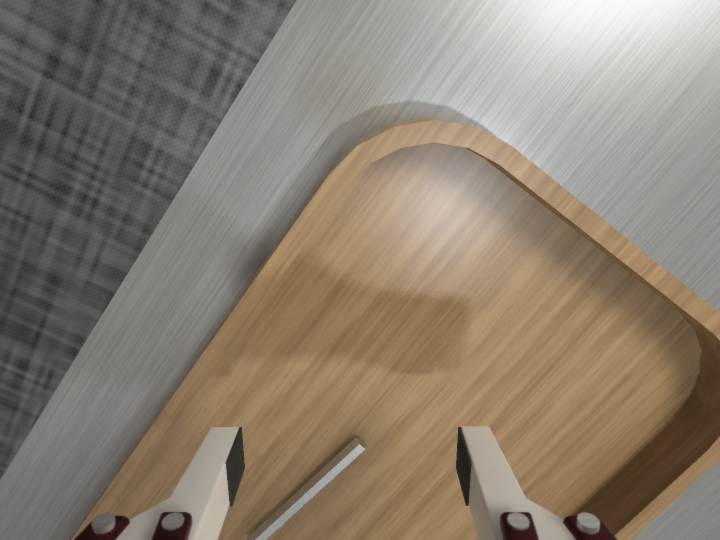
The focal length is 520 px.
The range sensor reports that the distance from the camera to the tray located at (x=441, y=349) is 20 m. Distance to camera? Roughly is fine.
That 20 m doesn't fit this picture. I'd estimate 20 cm.
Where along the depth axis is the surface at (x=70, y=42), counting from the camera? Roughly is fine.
17 cm
